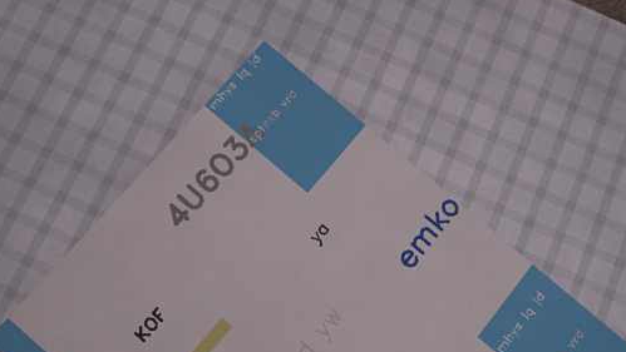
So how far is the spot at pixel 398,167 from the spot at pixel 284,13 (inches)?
around 4 inches
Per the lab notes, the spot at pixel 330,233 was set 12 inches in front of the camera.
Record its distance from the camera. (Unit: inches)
12 inches
